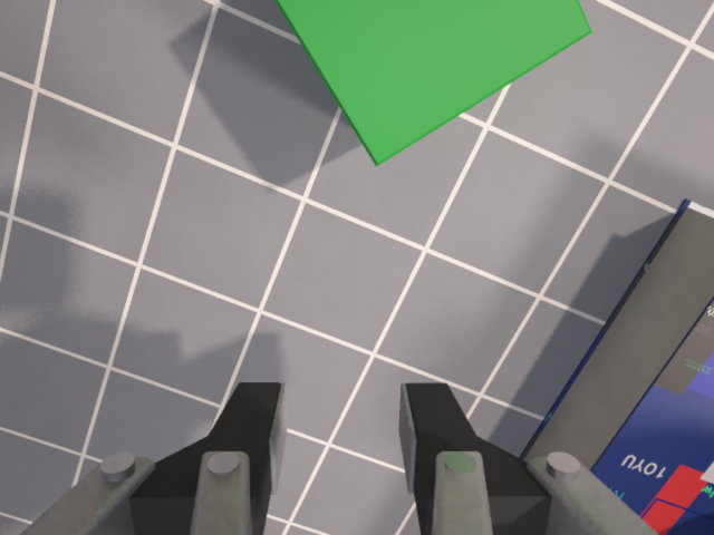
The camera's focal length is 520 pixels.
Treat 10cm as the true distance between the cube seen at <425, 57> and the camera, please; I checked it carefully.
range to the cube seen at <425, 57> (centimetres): 10
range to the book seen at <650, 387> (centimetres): 14.3
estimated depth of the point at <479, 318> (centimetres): 17.2
